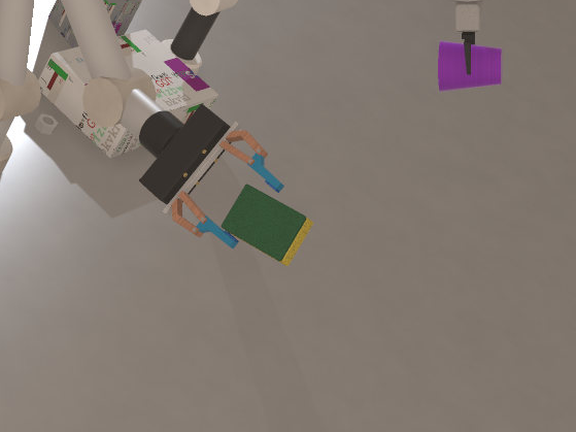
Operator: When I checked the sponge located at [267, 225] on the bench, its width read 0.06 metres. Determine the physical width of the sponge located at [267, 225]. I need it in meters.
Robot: 0.06 metres
